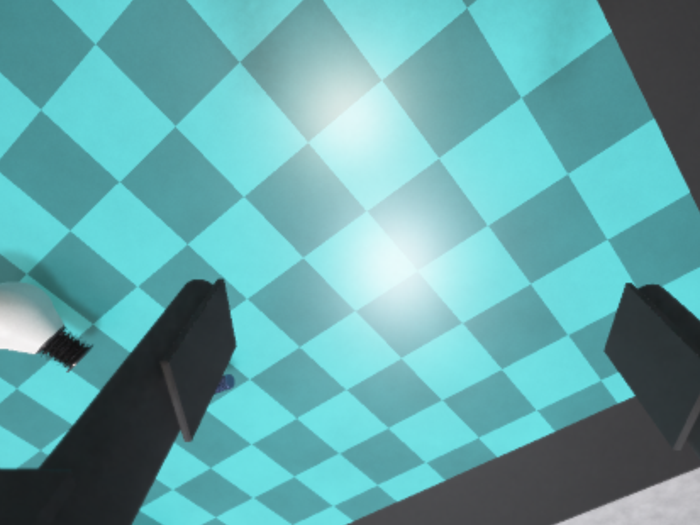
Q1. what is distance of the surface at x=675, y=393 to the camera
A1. 0.077 meters, roughly.

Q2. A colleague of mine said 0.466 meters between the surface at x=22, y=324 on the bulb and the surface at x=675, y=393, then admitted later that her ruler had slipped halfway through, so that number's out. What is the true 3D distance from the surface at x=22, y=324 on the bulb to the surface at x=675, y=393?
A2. It's about 0.243 meters.

